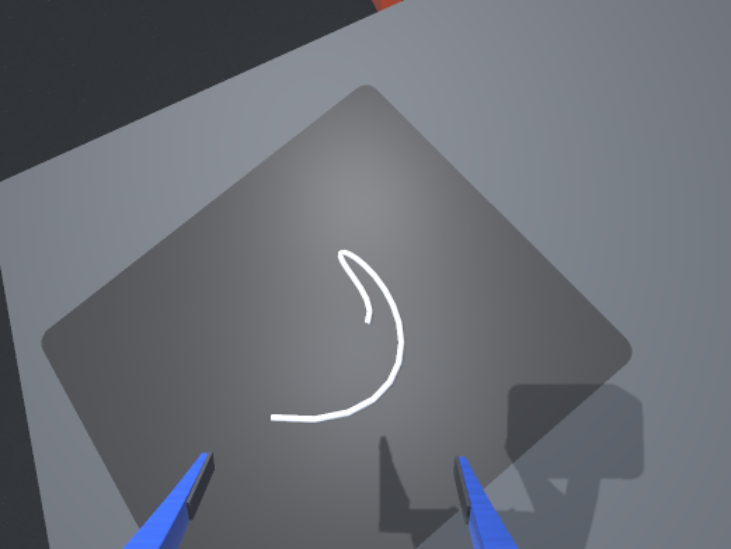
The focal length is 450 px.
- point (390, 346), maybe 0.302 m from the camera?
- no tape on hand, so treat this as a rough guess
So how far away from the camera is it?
I'd say 0.398 m.
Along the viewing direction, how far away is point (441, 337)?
It's 0.394 m away.
